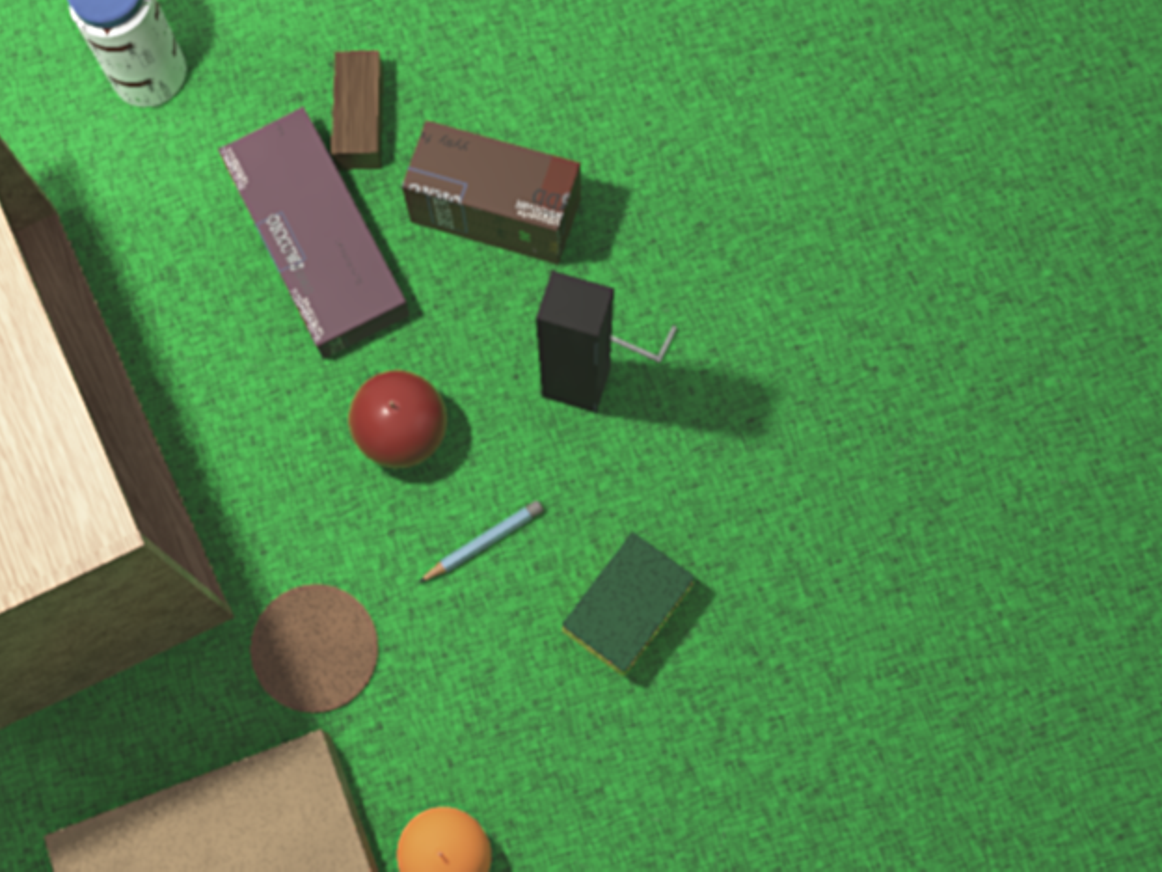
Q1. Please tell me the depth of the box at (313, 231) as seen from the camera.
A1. The camera sees the box at (313, 231) at a depth of 4.6 ft.

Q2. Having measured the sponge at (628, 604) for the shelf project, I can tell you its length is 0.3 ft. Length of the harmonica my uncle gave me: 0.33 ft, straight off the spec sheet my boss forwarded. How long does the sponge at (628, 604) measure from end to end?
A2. The span of the sponge at (628, 604) along its longest direction is 0.3 ft.

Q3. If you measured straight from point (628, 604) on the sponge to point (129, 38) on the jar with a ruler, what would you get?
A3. In the real scene, point (628, 604) on the sponge and point (129, 38) on the jar are separated by 1.9 ft, point to point.

